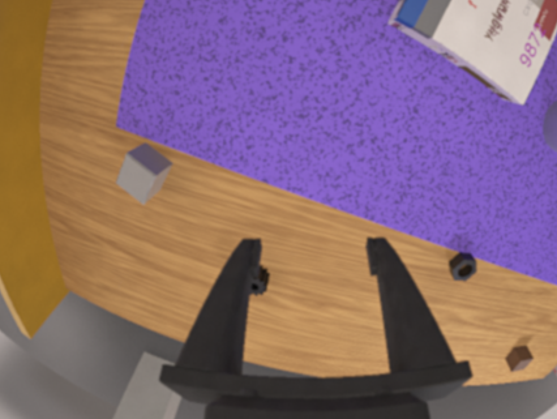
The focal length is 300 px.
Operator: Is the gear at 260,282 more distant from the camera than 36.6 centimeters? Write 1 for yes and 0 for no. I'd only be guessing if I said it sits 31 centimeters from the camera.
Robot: 0
